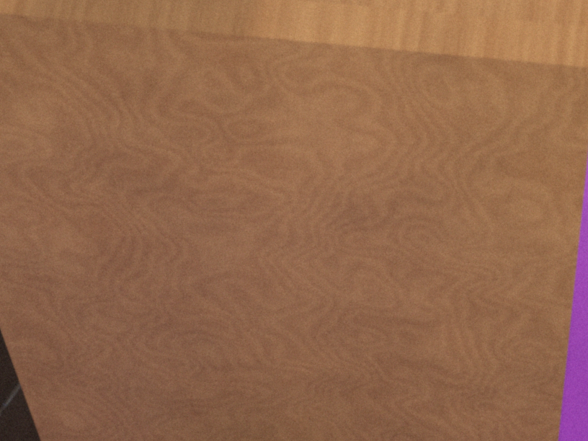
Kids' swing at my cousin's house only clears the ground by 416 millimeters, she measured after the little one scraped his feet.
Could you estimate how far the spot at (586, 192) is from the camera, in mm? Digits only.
1354
